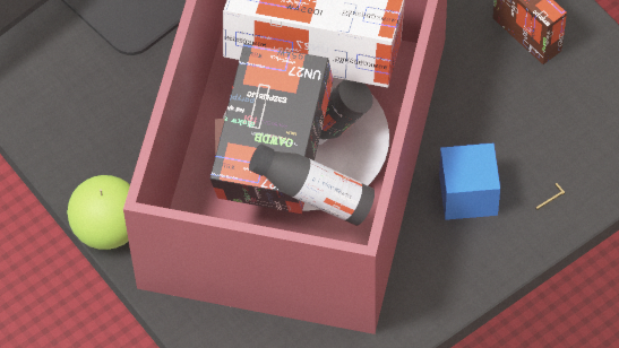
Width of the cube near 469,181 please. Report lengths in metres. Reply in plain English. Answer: 0.06 meters or so.
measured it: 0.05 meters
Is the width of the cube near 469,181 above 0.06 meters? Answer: No.
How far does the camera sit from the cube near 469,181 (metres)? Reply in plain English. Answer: The camera is 2.02 meters from the cube near 469,181.
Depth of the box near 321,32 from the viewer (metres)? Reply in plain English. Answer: It's 2 meters away.
